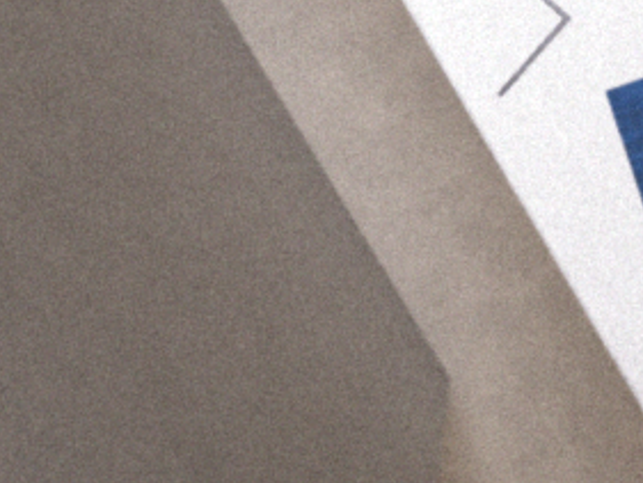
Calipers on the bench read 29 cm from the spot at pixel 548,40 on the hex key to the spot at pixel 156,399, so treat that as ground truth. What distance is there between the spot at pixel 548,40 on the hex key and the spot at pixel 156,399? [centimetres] 29 cm
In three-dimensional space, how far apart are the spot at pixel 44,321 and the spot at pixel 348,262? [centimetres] 55 cm
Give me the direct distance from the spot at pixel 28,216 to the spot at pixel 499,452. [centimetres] 79 cm
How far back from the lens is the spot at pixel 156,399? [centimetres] 50 cm
